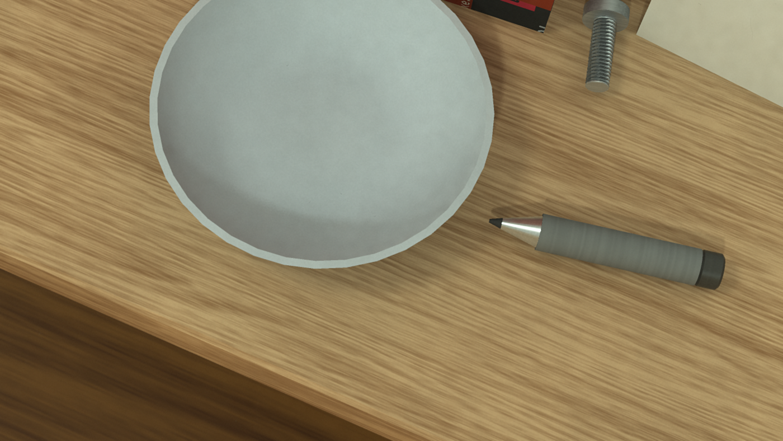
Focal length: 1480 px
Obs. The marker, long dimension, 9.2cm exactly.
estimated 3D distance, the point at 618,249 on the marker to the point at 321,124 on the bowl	12.8cm
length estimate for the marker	9.2cm
